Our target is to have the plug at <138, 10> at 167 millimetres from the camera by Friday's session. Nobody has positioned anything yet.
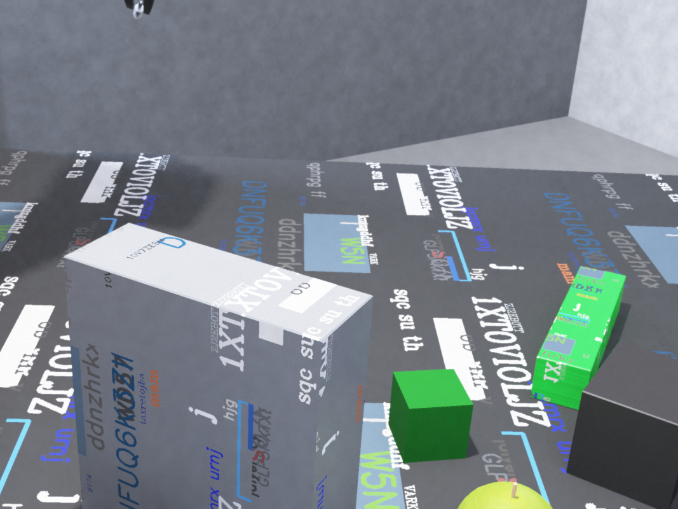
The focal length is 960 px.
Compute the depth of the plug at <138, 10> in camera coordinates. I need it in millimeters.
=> 971 millimetres
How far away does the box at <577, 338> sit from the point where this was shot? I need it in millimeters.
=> 789 millimetres
